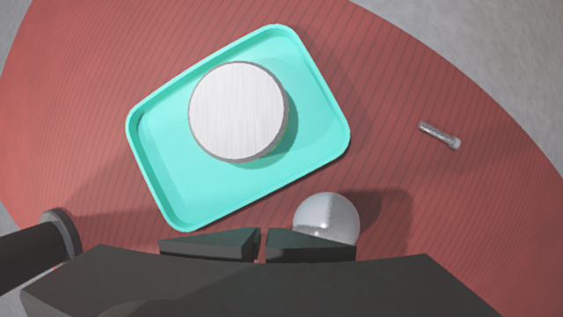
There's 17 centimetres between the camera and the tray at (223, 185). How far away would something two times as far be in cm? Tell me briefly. That comes to 34 cm.
